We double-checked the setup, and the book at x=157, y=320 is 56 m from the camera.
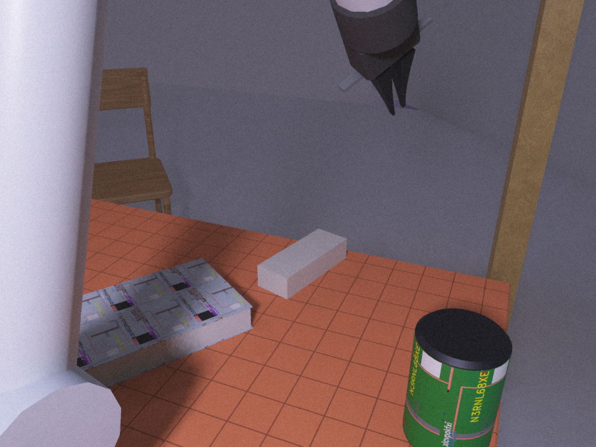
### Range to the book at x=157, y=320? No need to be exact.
About 56 centimetres, going by the photo. Is 56 m a typo?

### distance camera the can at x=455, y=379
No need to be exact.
39 centimetres

